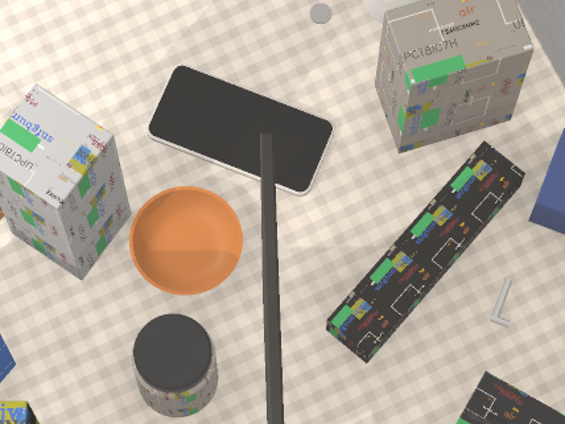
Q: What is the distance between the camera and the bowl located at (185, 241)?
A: It's roughly 171 centimetres from the lens.
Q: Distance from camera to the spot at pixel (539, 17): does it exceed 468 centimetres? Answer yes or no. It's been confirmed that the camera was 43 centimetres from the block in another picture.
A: No.
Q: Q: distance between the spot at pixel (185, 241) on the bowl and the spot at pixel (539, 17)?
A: roughly 111 centimetres
